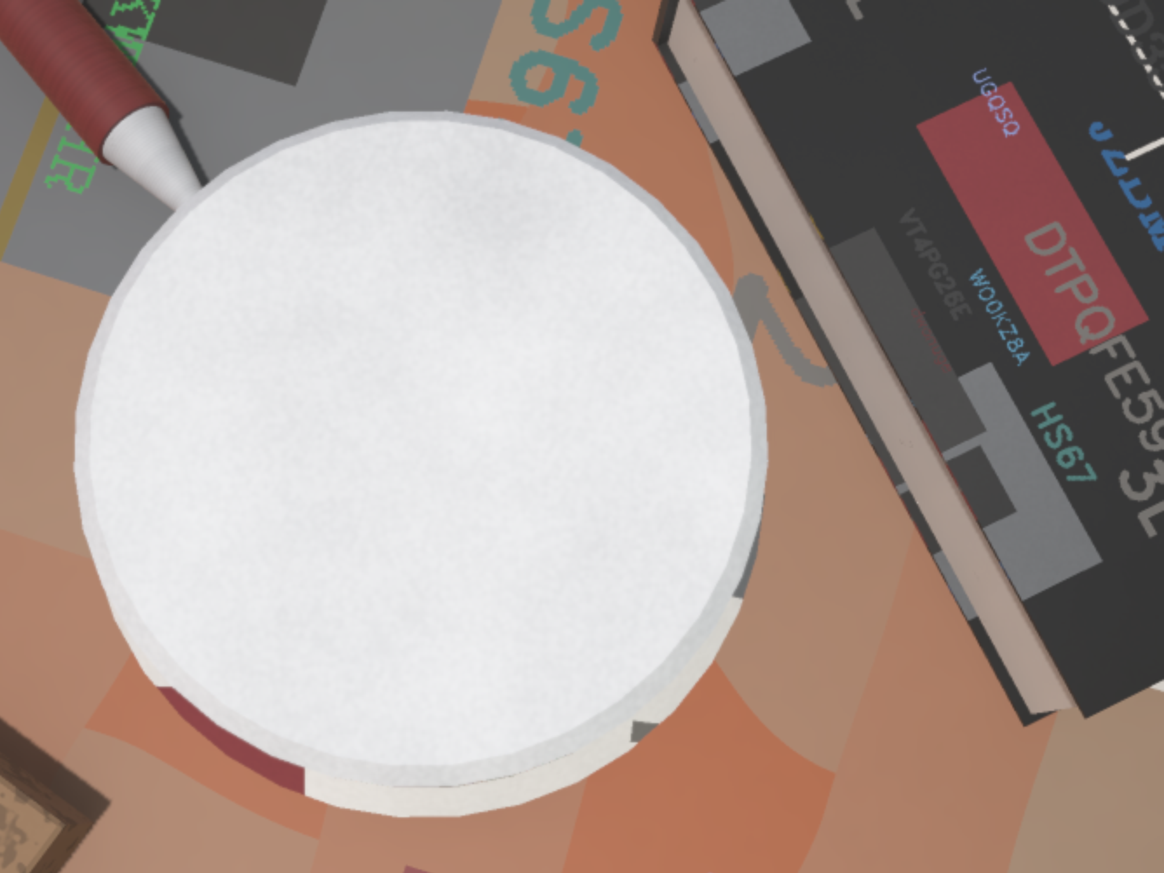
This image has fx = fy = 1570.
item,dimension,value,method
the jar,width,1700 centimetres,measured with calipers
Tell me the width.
I think there's been a mix-up: it looks like 6.8 centimetres, not 1700 centimetres.
